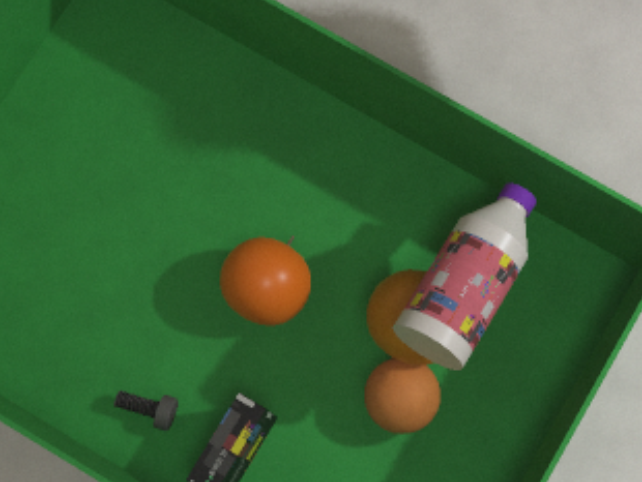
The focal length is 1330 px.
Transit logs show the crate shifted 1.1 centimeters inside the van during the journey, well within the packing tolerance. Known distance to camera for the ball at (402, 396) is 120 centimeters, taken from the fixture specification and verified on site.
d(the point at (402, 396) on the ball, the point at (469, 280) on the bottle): 15 centimeters.
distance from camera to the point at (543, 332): 128 centimeters.
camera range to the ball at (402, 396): 120 centimeters.
